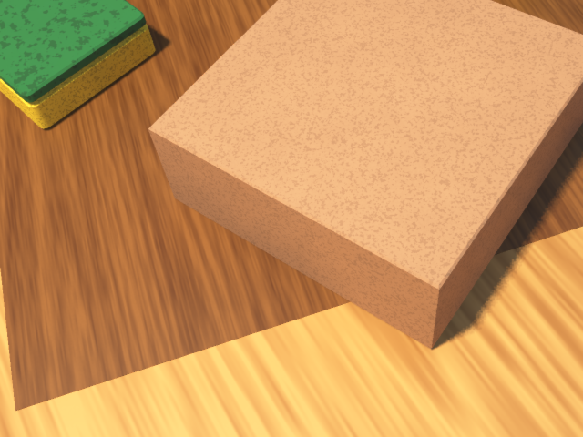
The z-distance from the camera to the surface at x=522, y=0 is 0.361 m.
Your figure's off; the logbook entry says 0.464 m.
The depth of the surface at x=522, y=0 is 0.464 m.
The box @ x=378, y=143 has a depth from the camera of 0.34 m.
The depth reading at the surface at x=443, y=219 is 0.314 m.
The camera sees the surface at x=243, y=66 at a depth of 0.374 m.
